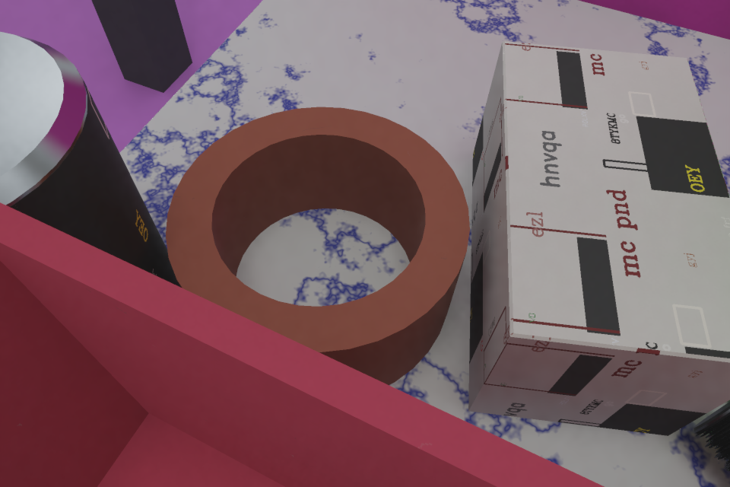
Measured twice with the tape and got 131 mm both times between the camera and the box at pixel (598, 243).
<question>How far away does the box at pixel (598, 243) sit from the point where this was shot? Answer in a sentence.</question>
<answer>The z-distance from the camera to the box at pixel (598, 243) is 131 mm.</answer>
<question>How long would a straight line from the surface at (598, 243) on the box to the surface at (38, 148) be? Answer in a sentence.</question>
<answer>The direct distance between the surface at (598, 243) on the box and the surface at (38, 148) works out to 118 mm.</answer>
